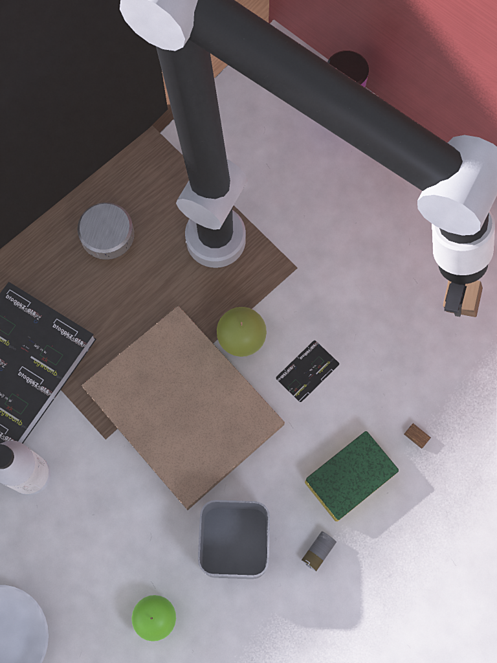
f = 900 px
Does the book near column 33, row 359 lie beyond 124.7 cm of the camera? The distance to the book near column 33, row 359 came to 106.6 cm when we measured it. no
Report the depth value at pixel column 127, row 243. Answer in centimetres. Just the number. 110.9
